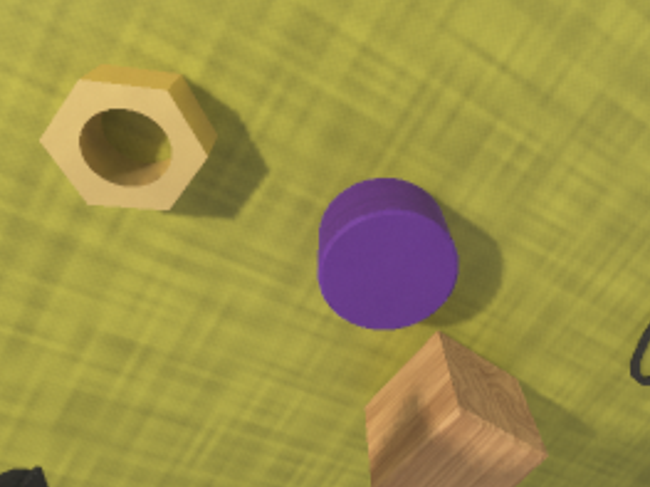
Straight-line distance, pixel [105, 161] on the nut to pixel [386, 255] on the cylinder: 0.076m.
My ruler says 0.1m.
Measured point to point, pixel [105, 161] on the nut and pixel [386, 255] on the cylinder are 0.1m apart.
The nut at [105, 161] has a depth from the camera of 0.234m.
